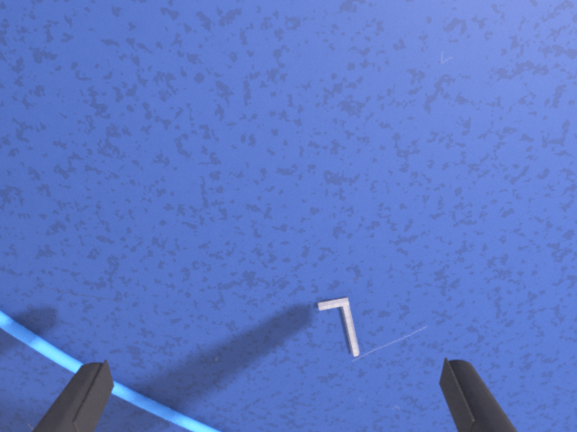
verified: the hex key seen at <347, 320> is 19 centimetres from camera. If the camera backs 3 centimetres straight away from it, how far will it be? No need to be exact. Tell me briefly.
That would be 22 centimetres.
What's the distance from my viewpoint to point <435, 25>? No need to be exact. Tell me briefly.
Measured from the camera, point <435, 25> is 14 centimetres away.
